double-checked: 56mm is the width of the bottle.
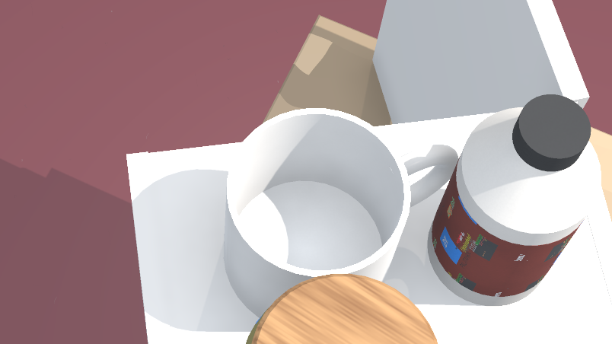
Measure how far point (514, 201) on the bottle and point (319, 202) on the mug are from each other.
Approx. 125mm.
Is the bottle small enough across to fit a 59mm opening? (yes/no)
Yes.
